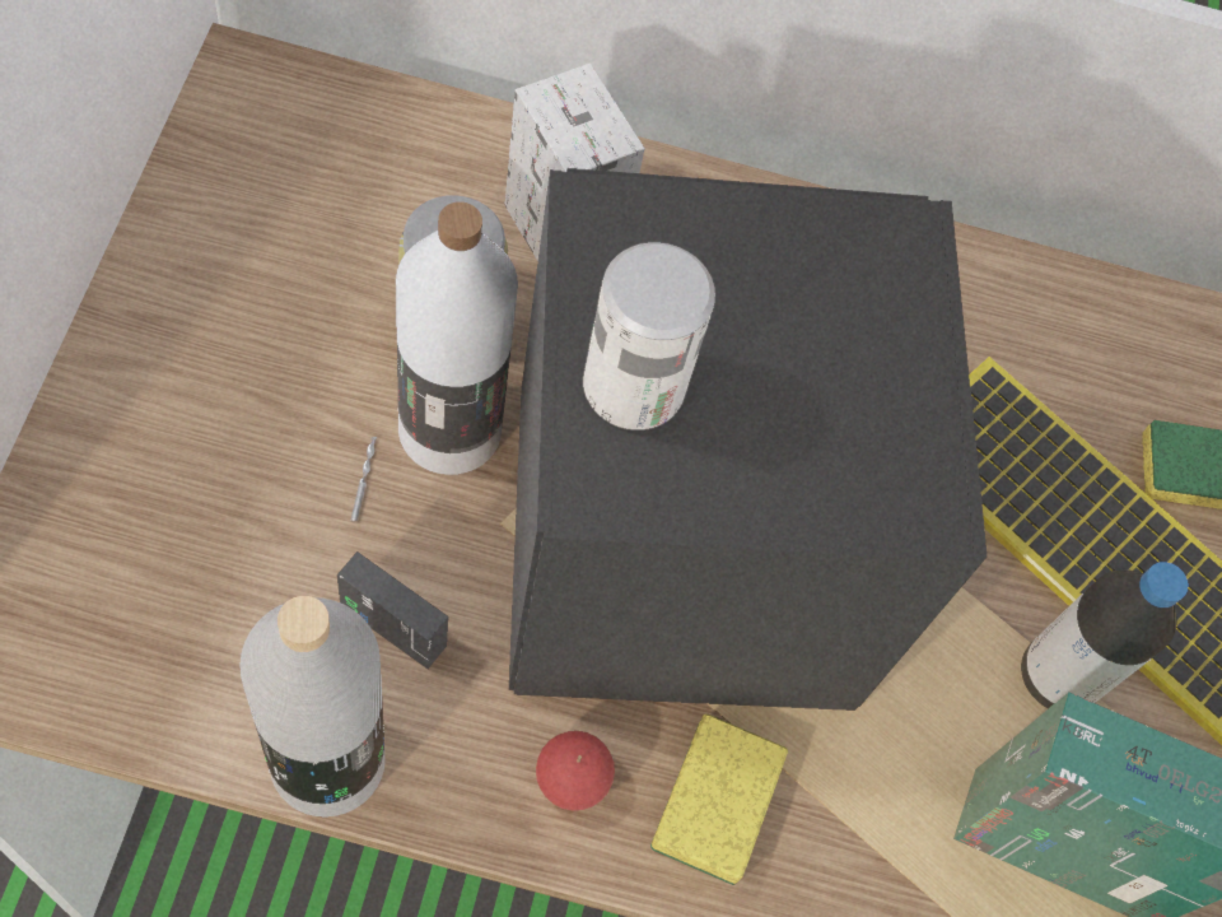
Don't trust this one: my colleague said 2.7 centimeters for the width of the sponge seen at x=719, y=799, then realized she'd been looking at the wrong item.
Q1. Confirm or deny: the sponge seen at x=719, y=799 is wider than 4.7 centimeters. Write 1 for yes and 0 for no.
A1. 1

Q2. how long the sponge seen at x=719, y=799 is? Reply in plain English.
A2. Along its longest axis, the sponge seen at x=719, y=799 measures 11.3 centimeters.

